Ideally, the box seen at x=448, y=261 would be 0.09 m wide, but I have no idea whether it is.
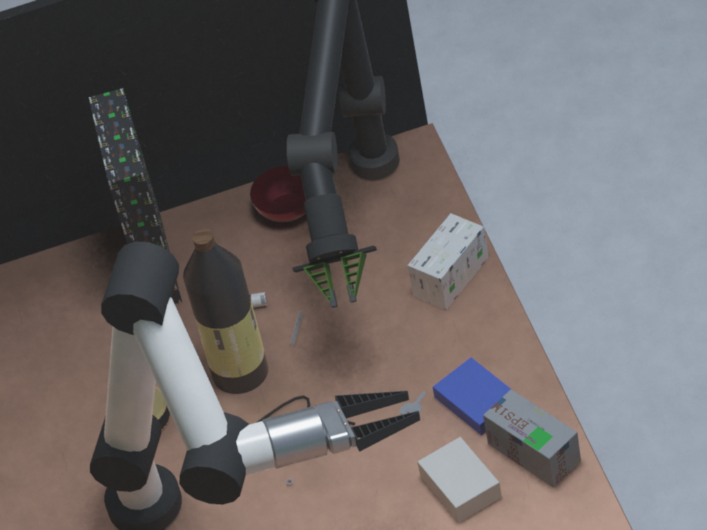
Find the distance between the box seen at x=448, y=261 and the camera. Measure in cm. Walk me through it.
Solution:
Actual size: about 9.3 cm
Edge pixels: (426, 243), (470, 279)
Size in the image = sqrt((470 - 426)^2 + (279 - 243)^2) = 57 px
Focal length: about 2570 px
Distance from the camera = focal length * actual size / size in the image = 2570 * 9.3 / 57 = 419.3 cm
